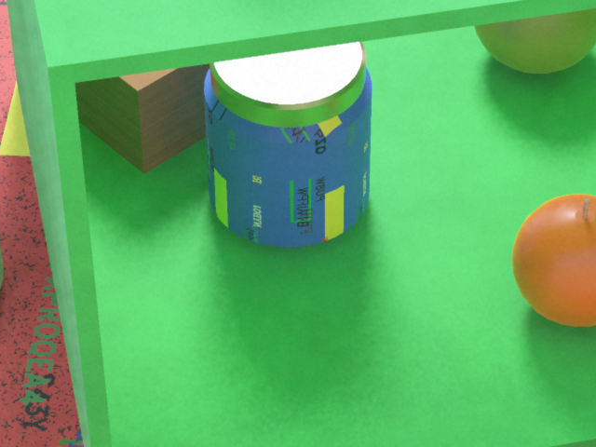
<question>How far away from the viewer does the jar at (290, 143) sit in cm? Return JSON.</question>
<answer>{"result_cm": 103.2}</answer>
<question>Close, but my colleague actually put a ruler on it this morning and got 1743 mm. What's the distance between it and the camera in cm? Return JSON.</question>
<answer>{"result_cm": 174.3}</answer>
